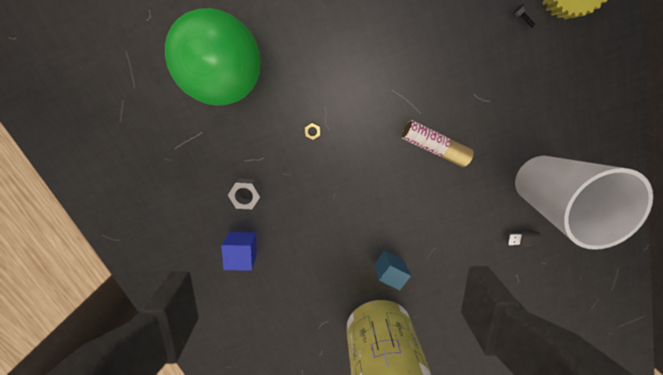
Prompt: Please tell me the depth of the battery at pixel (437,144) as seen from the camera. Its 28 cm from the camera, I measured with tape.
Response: 28 cm

